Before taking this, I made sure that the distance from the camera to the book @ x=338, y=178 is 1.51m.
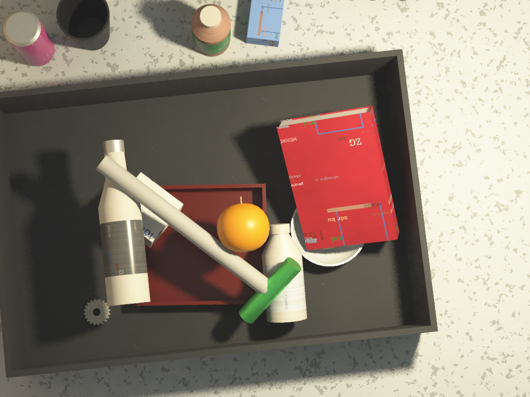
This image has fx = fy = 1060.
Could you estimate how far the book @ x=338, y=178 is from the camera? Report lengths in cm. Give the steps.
Depth = 151.0 cm, as given
So the depth is 151.0 cm.
